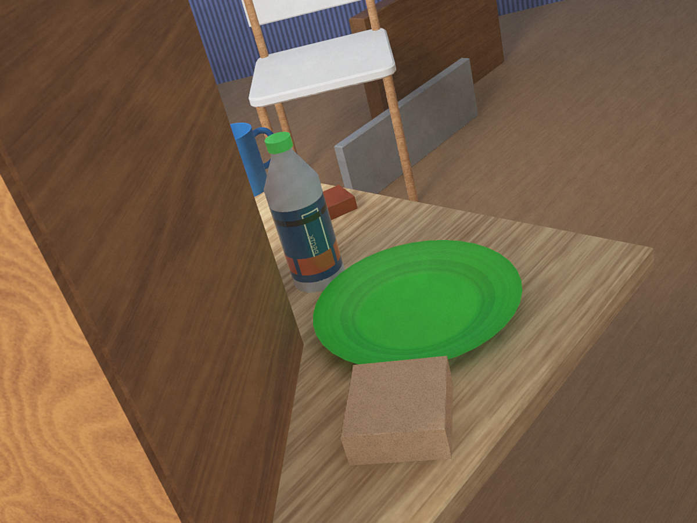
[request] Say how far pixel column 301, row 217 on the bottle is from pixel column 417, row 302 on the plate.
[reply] 17 centimeters.
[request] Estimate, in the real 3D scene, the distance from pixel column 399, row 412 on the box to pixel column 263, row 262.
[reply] 20 centimeters.
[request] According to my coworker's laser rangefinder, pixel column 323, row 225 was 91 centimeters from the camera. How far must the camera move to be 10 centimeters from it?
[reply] 81 centimeters.
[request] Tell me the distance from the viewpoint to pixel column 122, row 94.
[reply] 51 centimeters.
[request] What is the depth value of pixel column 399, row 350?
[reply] 81 centimeters.
